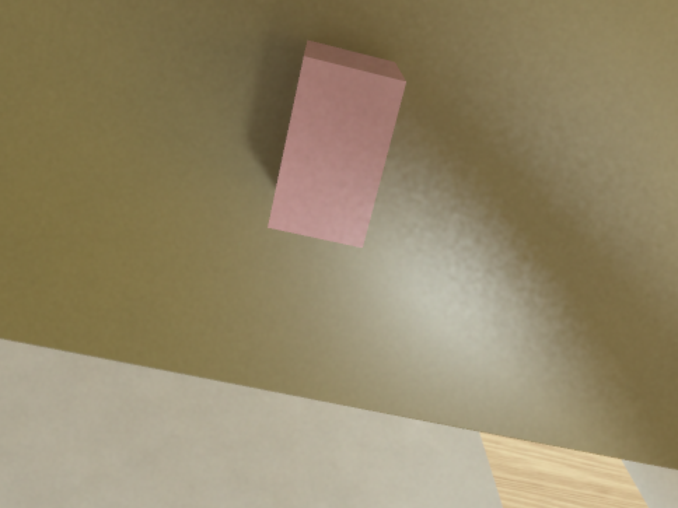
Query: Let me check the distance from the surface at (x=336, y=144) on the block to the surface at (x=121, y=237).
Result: 13.9 cm.
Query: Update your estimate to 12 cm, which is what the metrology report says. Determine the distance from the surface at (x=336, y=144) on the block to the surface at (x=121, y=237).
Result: 12 cm.
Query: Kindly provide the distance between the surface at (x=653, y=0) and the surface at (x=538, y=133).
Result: 6.9 cm.
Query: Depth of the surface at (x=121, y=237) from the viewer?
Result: 34.6 cm.
